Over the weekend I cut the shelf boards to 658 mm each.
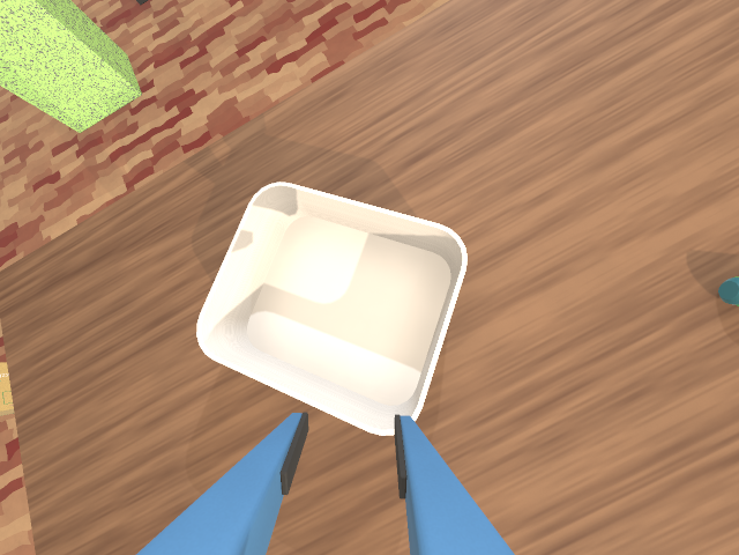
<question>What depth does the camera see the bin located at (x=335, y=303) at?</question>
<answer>243 mm</answer>
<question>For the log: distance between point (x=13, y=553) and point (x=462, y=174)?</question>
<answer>2089 mm</answer>
